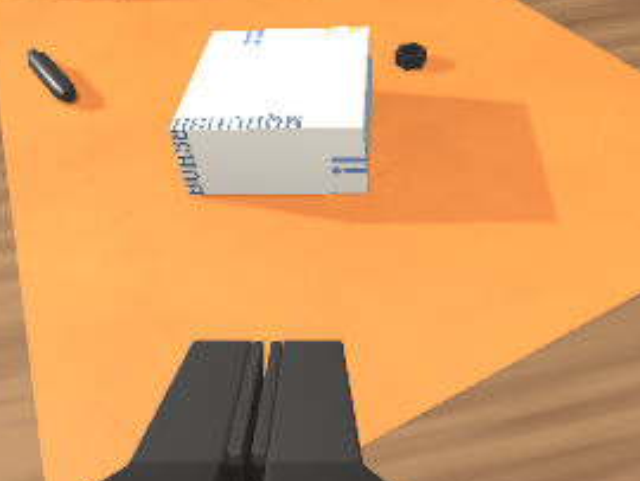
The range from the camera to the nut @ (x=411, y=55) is 28.1 cm.
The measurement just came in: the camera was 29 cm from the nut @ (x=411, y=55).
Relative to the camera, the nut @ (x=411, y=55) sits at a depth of 29 cm.
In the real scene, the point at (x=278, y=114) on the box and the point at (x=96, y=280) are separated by 8.3 cm, point to point.
